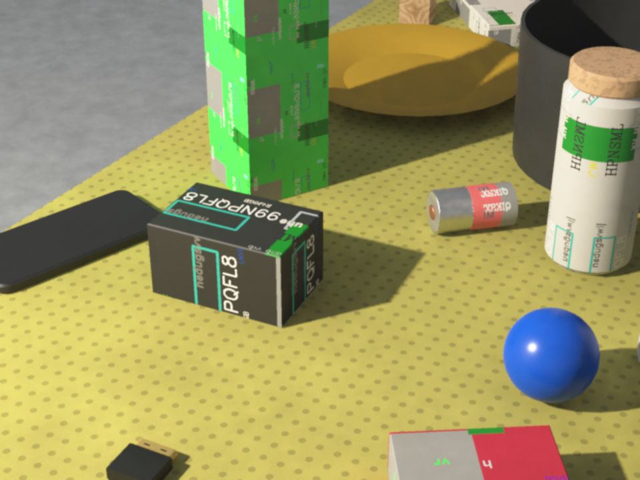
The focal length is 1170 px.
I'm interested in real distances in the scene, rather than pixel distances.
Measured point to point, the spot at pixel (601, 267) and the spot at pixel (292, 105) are 257 millimeters apart.
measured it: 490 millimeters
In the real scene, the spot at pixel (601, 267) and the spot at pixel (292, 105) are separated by 490 millimeters, point to point.
